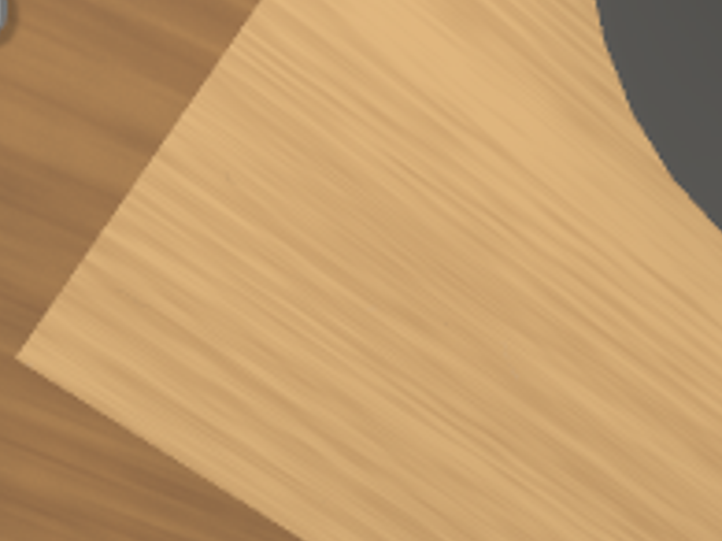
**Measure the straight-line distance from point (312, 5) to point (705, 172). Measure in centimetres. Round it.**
approximately 9 centimeters

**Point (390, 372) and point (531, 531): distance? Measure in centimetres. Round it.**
approximately 6 centimeters

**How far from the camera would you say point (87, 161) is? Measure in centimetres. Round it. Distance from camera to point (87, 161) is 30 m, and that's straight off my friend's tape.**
I think there's been a mix-up: it looks like 30 centimeters, not 30 m.

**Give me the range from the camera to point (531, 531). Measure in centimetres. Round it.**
approximately 31 centimeters

